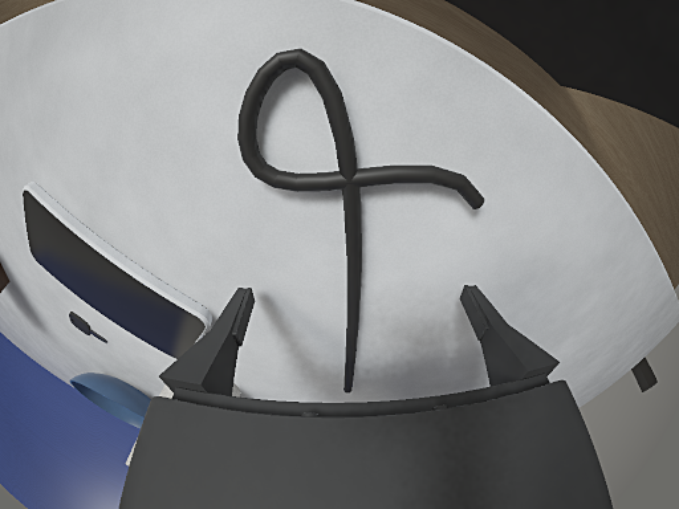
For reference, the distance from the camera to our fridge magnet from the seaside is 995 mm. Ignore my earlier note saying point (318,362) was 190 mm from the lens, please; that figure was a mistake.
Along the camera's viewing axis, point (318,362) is 161 mm out.
